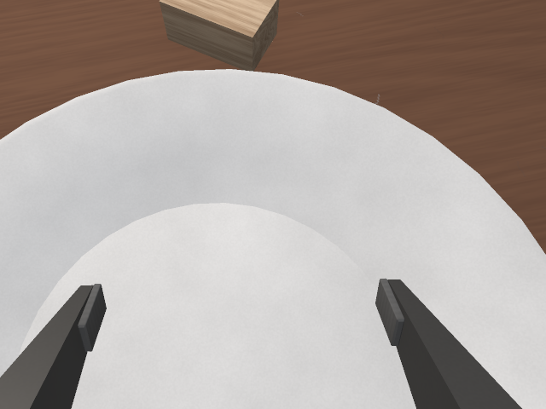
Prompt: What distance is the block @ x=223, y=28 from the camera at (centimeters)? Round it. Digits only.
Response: 20

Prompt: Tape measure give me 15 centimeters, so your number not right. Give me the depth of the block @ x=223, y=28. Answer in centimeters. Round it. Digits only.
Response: 15

